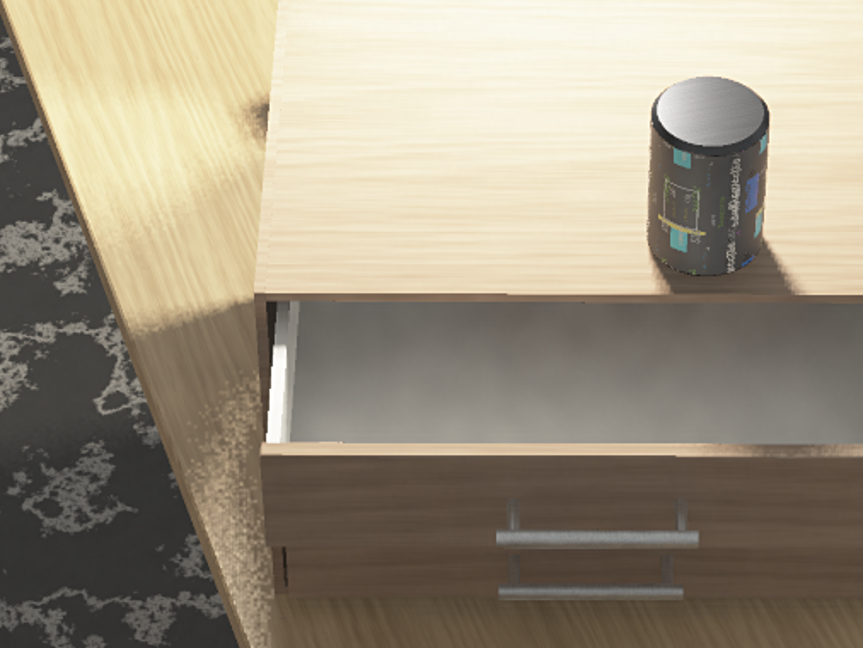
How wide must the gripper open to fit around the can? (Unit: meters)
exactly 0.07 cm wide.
It looks closer to 0.07 metres, so I'd double-check that 0.07 cm.
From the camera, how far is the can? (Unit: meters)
2.2 metres
